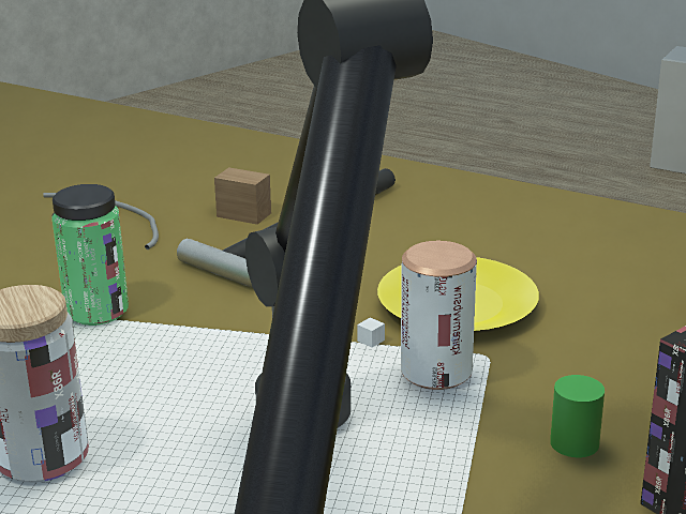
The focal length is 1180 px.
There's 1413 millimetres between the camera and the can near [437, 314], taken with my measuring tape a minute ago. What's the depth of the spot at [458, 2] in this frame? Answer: The depth of the spot at [458, 2] is 7174 millimetres.
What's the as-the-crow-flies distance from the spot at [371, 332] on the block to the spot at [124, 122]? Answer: The segment joining the spot at [371, 332] on the block and the spot at [124, 122] has a length of 1010 millimetres.
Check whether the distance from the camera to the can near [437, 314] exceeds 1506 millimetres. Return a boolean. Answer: False
